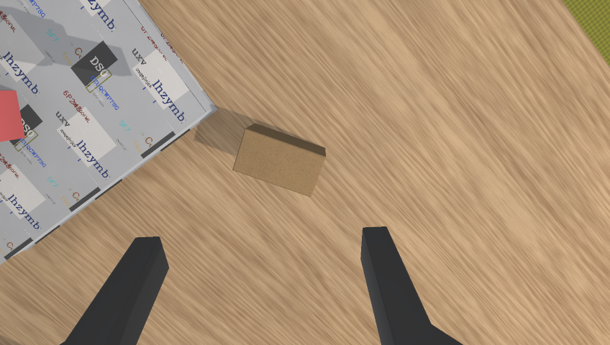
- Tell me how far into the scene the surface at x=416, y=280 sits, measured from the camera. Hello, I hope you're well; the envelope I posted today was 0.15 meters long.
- 0.322 meters from the camera.
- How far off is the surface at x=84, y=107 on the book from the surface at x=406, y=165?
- About 0.263 meters apart.
